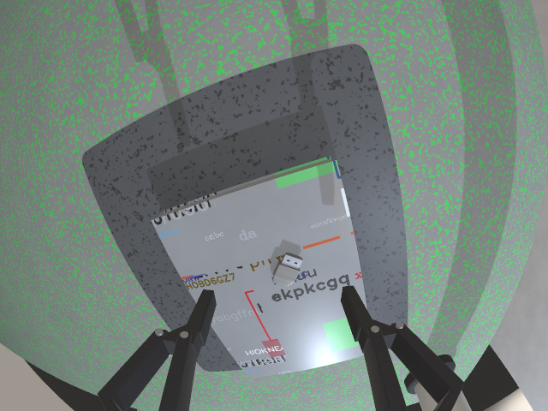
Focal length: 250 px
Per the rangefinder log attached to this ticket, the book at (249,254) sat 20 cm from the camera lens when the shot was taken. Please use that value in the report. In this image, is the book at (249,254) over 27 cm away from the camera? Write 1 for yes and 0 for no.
0
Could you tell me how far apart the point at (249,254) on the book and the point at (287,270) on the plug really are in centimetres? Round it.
Straight line: 3 cm.
